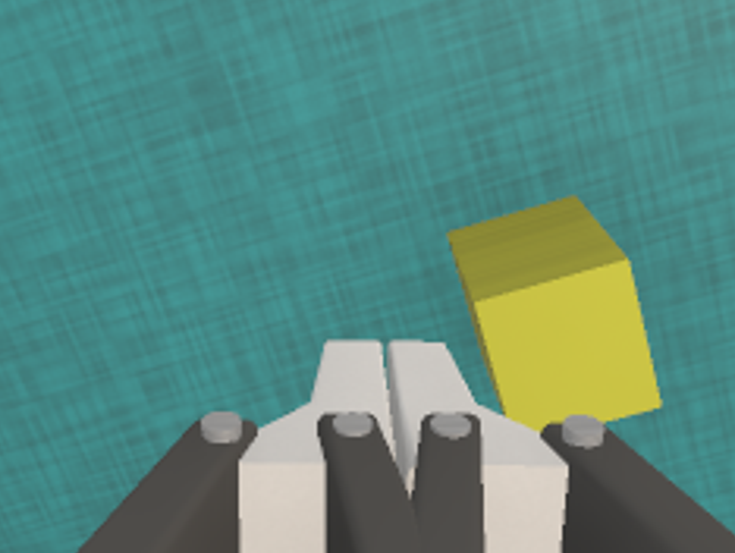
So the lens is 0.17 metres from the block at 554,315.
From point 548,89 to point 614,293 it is 0.04 metres.
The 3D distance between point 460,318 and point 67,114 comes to 0.09 metres.
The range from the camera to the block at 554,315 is 0.17 metres.
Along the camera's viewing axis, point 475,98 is 0.19 metres out.
